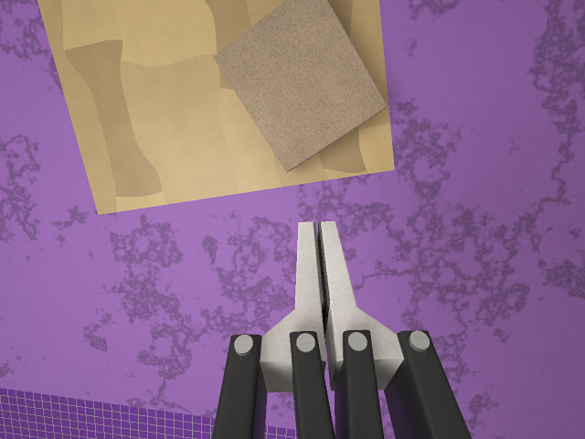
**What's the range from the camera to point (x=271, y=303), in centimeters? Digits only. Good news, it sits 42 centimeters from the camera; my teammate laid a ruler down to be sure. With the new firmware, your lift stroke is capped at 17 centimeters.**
42

